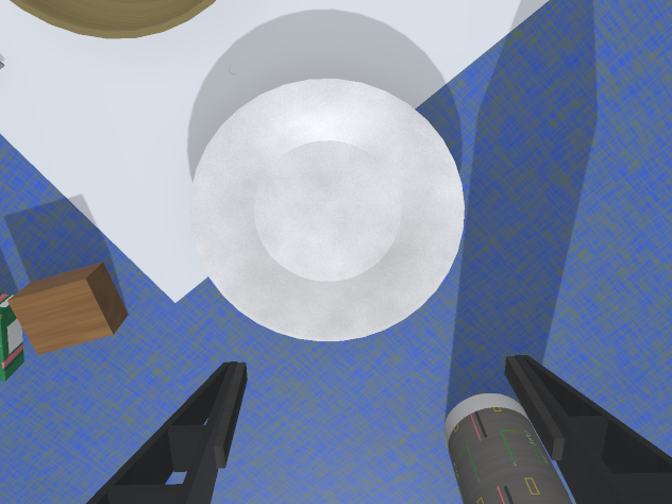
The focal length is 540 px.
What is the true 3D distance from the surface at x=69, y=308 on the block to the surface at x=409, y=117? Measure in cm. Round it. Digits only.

22

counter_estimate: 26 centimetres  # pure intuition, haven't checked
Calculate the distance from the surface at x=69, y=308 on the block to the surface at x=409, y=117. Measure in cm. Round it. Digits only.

22

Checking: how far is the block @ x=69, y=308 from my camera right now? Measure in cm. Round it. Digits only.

31

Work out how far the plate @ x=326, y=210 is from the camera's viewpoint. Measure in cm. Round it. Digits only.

31

